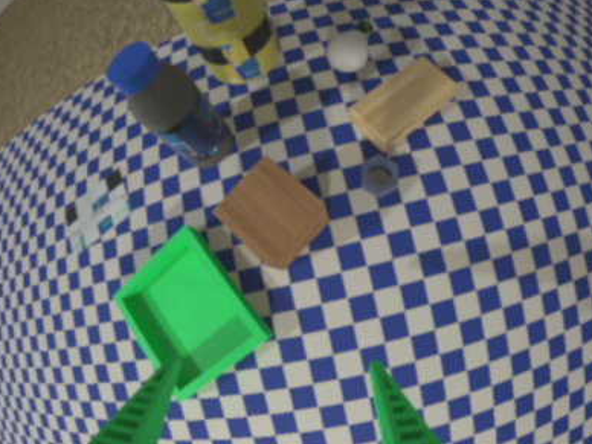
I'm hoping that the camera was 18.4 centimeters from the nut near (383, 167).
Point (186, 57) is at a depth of 29.1 centimeters.
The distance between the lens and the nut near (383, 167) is 22.6 centimeters.
